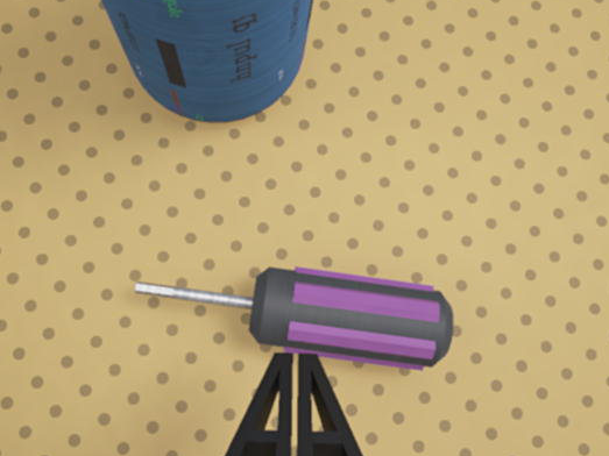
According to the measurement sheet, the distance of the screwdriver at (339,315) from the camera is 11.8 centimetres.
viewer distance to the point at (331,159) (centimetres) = 14.1
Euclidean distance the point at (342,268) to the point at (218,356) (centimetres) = 3.3
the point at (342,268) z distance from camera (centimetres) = 13.6
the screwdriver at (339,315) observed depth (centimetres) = 11.8
